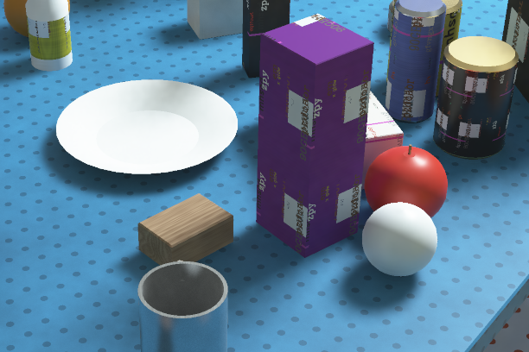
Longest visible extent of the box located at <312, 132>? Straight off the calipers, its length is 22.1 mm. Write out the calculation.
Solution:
22.1 mm can't be right, so I'll go by the picture.
Distance from the camera ≈ 104.5 cm
Edge pixels: (311, 254), (317, 14)
Apparent span = √((317 − 311)² + (254 − 14)²) = 240 px
Focal length ≈ 1150 px
True span = distance from the camera × apparent span ÷ focal length = 104.5 × 240 ÷ 1150 = 21.8 cm
